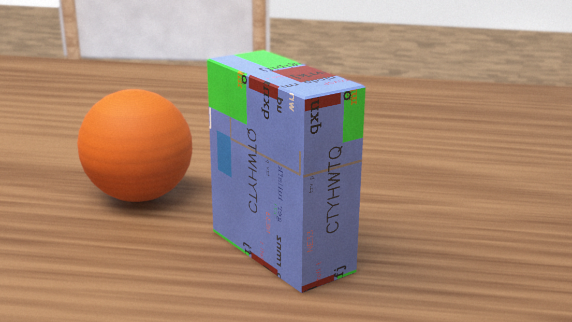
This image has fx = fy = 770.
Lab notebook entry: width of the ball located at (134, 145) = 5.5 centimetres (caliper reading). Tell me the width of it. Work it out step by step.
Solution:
Physical span ≈ 5.5 cm (from the question)
So the width is 5.5 cm.
